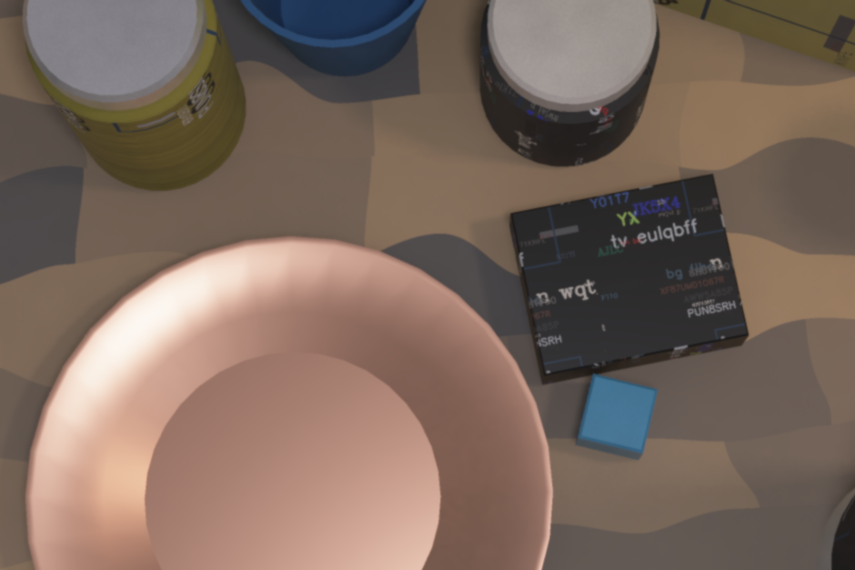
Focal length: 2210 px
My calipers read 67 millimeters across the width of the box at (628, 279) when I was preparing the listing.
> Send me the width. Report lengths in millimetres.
67 millimeters
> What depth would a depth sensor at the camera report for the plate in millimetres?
708 millimeters
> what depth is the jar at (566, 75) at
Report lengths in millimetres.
656 millimeters
